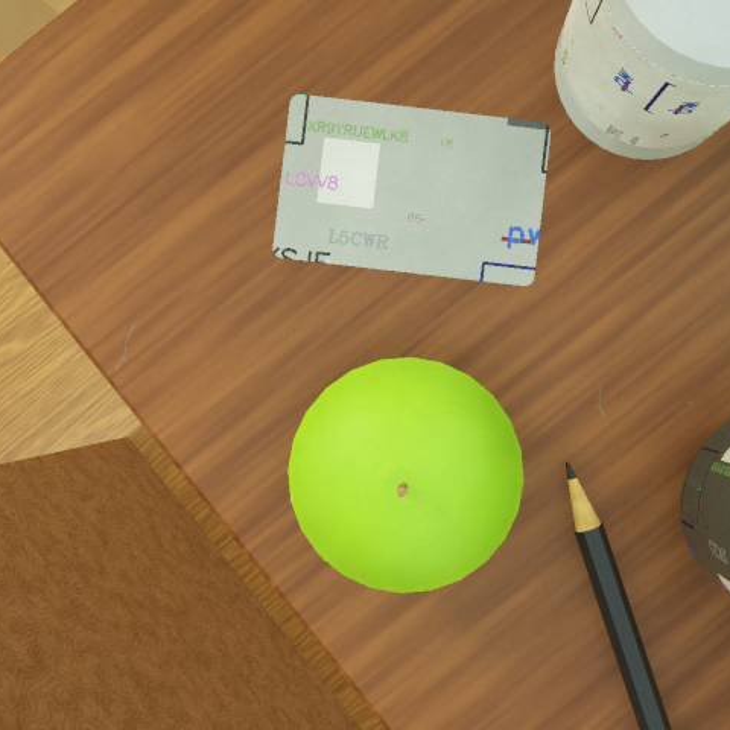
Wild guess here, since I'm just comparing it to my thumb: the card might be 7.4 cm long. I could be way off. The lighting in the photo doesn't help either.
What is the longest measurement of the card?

8.6 cm.

